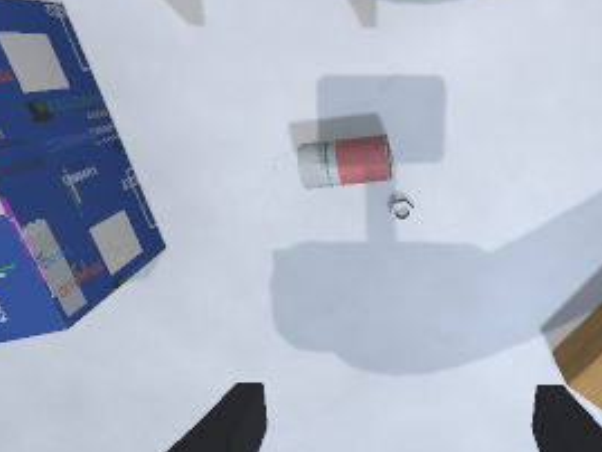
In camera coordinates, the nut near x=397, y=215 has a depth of 28.6 cm.
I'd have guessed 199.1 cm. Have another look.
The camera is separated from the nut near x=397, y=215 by 28.6 cm.
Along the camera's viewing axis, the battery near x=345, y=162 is 25.9 cm out.
